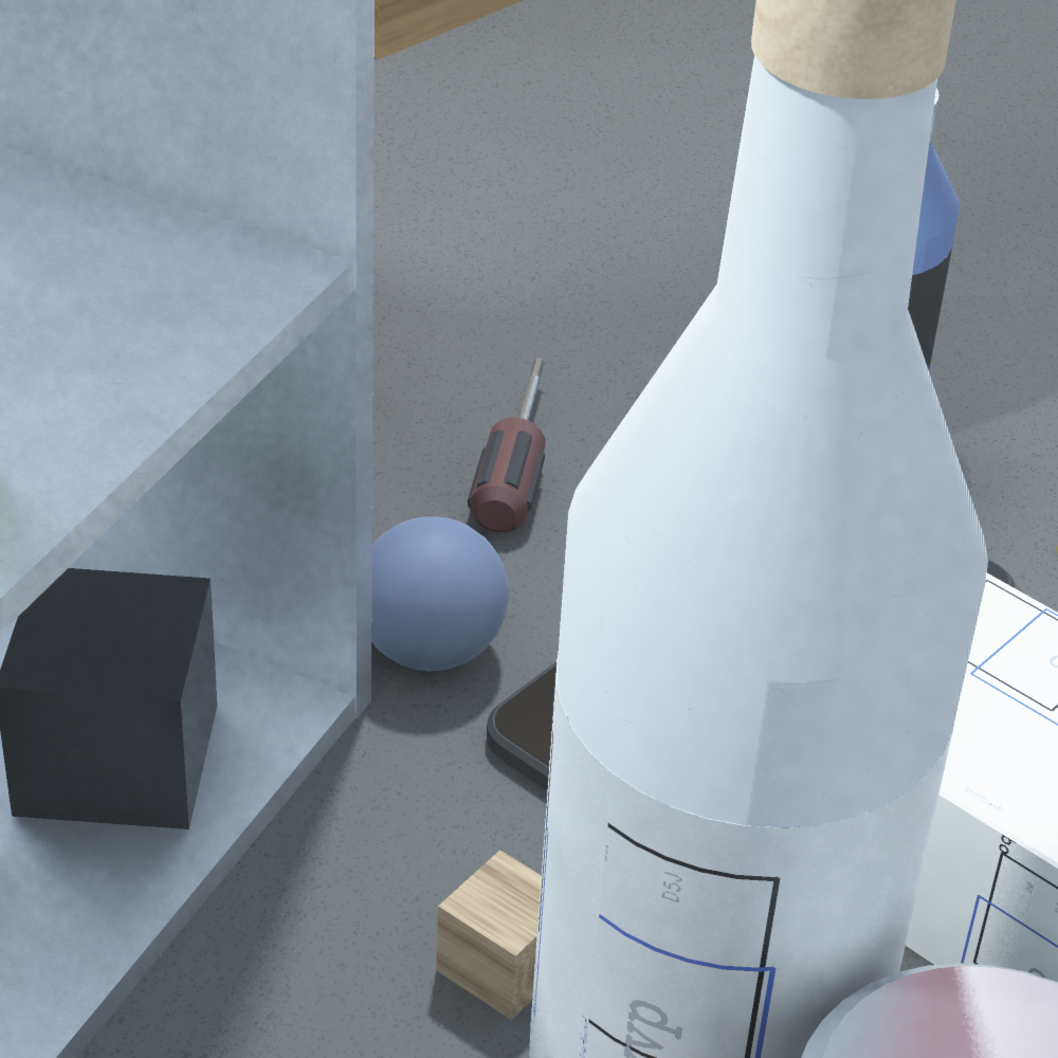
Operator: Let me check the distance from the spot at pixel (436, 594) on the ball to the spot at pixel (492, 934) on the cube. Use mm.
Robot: 110
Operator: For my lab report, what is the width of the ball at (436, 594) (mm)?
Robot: 38
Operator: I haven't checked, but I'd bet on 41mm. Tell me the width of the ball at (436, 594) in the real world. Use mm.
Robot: 38
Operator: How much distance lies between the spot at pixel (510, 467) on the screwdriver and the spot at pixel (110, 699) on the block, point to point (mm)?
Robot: 174
